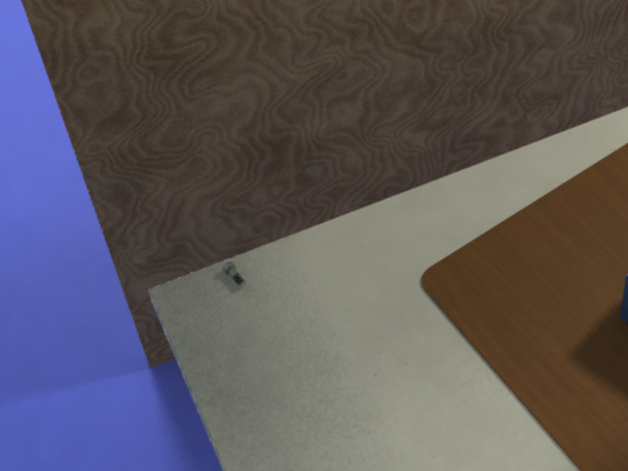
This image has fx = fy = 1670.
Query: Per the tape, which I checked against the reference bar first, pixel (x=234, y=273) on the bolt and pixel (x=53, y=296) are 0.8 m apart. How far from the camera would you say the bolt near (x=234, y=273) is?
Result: Around 1.62 m
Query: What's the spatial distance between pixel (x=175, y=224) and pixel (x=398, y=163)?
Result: Around 0.3 m
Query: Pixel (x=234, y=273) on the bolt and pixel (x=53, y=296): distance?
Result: 0.8 m
